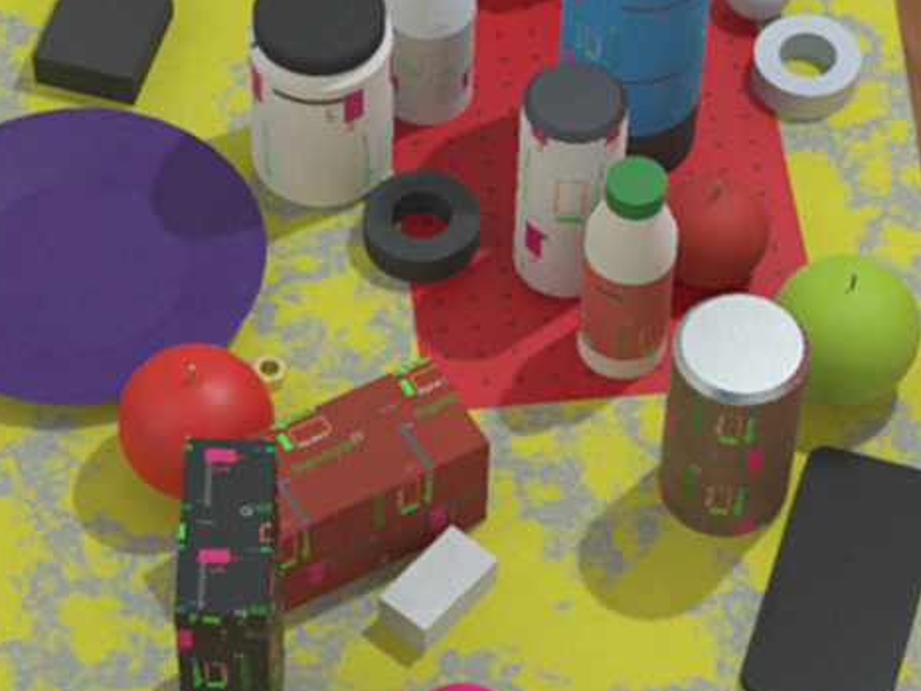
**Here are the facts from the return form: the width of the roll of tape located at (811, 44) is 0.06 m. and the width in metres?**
0.06 m.

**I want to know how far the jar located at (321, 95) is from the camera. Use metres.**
1.93 m.

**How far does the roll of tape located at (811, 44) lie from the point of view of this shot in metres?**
2.07 m.

